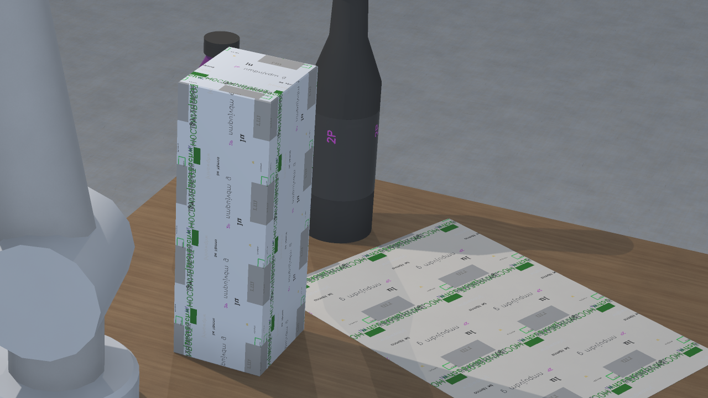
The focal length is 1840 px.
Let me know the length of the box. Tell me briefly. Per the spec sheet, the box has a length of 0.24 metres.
The longest visible dimension of the box is 0.24 metres.
